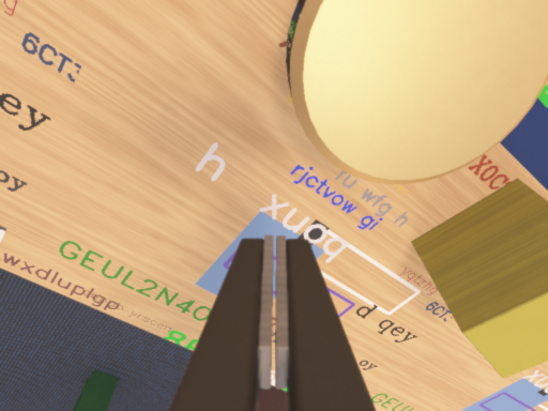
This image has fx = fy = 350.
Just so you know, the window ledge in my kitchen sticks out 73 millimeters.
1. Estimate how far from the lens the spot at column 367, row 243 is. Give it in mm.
189
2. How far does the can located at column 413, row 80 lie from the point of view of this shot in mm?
110
